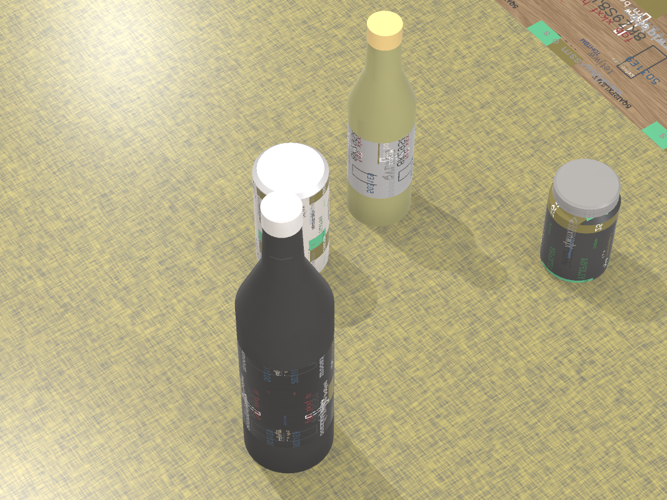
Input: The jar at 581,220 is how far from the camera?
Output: 1.53 m
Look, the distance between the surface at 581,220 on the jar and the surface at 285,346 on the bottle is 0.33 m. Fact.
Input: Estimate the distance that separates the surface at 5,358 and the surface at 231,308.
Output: 0.2 m
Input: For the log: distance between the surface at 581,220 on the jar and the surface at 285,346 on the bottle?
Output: 0.33 m
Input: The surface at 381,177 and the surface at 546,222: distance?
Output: 0.15 m
